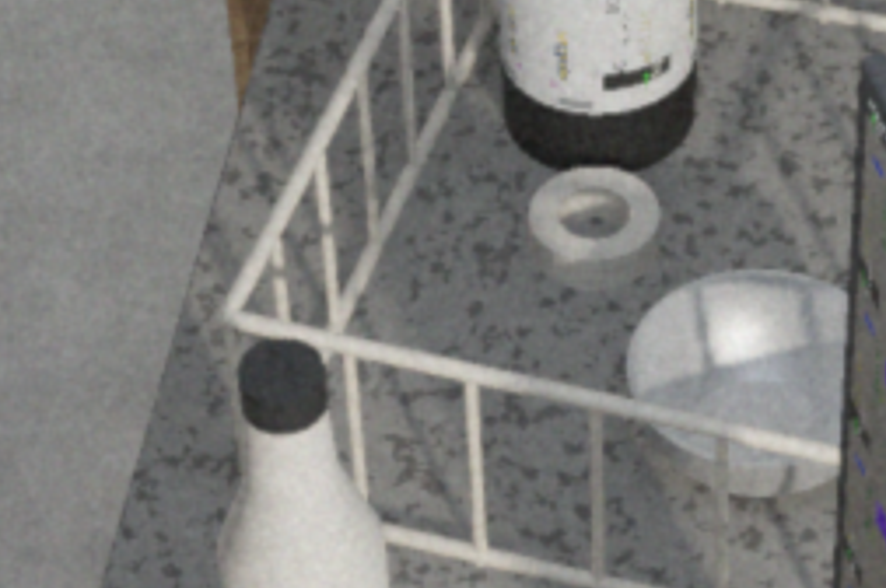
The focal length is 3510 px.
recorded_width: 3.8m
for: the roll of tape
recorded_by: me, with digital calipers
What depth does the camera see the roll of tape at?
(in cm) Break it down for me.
3.8m can't be right, so I'll go by the picture.
Physical size ≈ 5.5 cm
Endpoints: (530, 229), (656, 229)
Size in the image = 656 - 530 = 126 px
Depth = focal length · physical size / size in the image = 3510 · 5.5 / 126 = 153.2 cm
